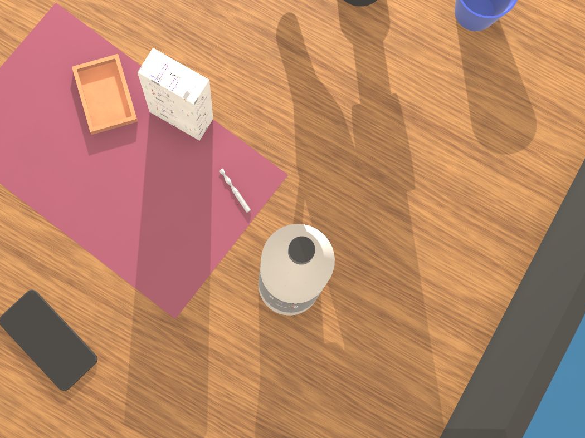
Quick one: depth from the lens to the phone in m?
The depth is 1.403 m.

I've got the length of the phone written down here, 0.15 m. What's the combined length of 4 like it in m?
That comes to 0.6 m.

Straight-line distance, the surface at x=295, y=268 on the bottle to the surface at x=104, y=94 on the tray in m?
0.517 m

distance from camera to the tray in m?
That's 1.573 m.

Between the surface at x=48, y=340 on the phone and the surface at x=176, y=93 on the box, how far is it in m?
Straight line: 0.422 m.

